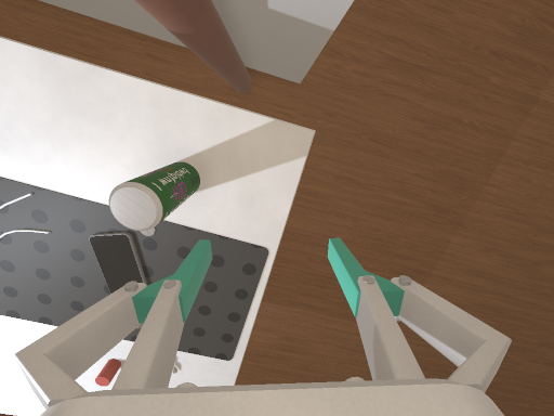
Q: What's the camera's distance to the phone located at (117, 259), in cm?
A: 38.9
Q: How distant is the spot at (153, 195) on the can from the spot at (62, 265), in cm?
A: 33.6
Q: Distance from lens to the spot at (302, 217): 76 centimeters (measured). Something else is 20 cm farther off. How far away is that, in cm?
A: 96
